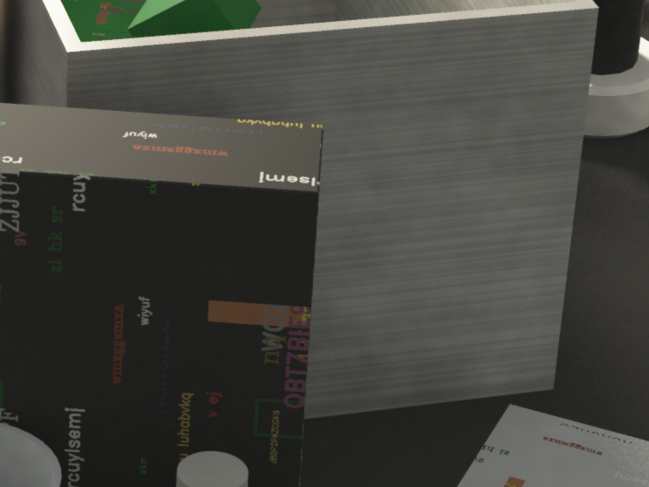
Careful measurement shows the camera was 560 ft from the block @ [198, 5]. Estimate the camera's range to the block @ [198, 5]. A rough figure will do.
I think there's been a mix-up: it looks like 5 ft, not 560 ft.
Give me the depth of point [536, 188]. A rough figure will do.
5 ft
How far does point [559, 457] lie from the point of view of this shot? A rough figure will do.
5 ft
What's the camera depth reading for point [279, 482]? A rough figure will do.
4 ft
